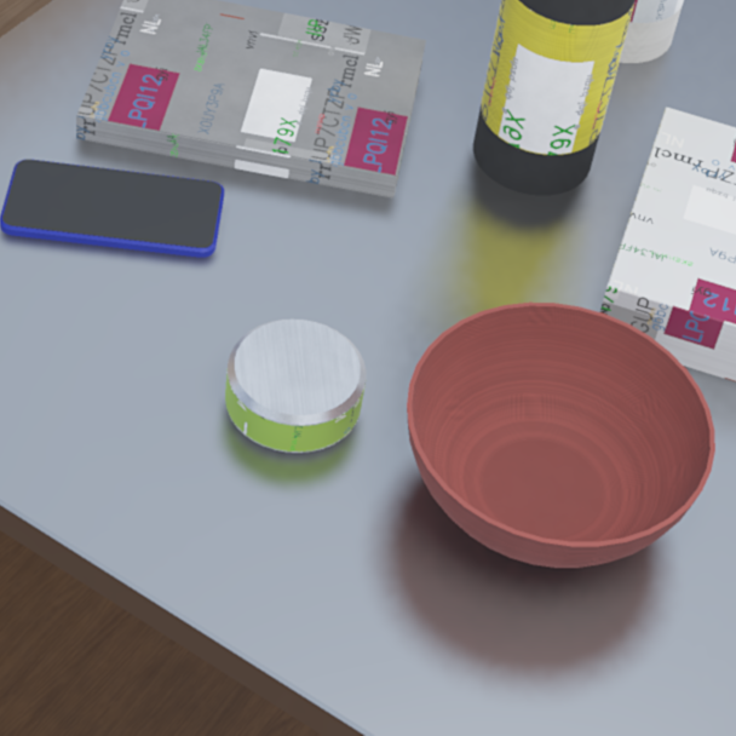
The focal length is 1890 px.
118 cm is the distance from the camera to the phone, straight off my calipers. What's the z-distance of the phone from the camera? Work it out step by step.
Distance ≈ 118.0 cm (from the question)
Answer: 118.0 cm
